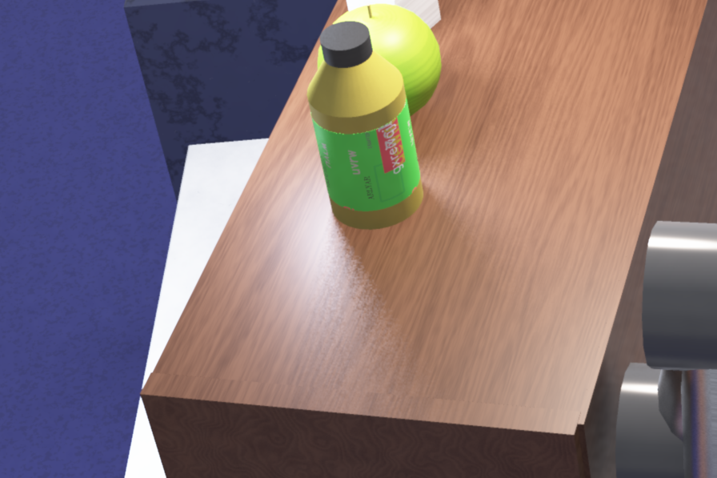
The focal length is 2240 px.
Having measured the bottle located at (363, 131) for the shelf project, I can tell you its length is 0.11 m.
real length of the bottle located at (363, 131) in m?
0.11 m
